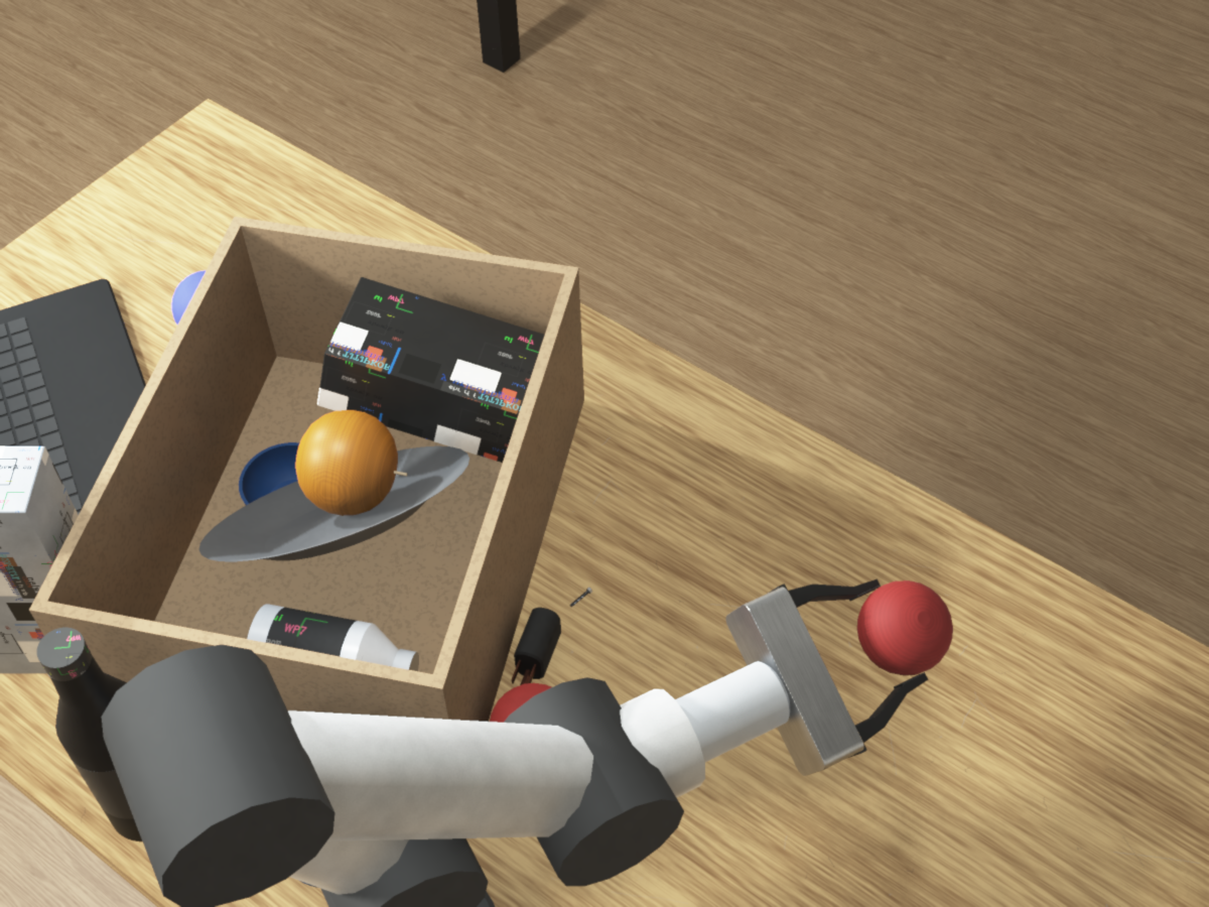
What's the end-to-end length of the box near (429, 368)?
The overall length of the box near (429, 368) works out to 16 cm.

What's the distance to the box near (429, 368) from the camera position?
The range from the camera to the box near (429, 368) is 126 cm.

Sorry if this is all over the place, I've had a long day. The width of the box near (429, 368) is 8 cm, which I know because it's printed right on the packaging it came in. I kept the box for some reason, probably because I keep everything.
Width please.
In reality, the box near (429, 368) is 8 cm wide.

